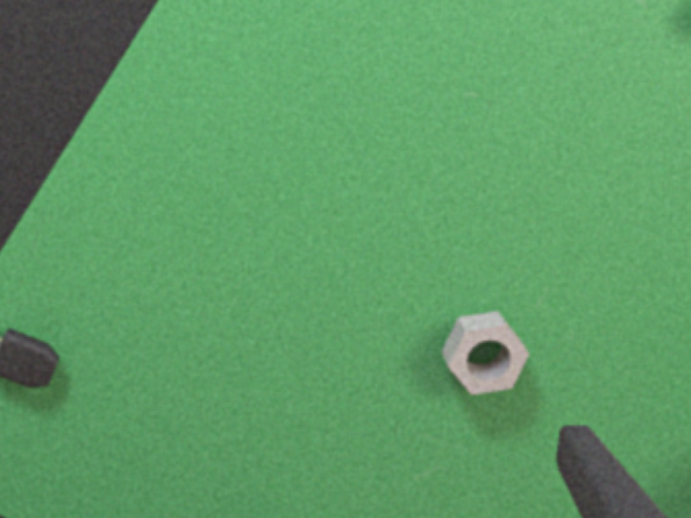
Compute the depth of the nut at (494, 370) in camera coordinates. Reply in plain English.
Roughly 37.2 cm from the viewpoint.
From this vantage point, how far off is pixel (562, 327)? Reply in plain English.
Roughly 37.7 cm.
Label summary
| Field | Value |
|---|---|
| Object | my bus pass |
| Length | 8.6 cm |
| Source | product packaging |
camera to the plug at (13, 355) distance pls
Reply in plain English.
It's 35.3 cm away.
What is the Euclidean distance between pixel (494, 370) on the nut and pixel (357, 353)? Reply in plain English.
Just about 5.1 cm.
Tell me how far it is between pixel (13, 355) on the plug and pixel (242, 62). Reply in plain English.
Around 13.6 cm.
